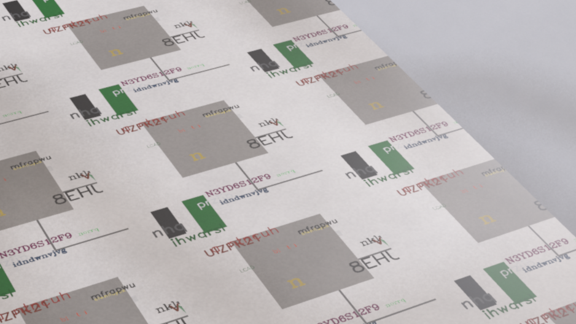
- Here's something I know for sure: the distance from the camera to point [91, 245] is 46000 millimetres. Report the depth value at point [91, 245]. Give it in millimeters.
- That 46000 millimetres doesn't fit this picture. I'd estimate 329 millimetres.
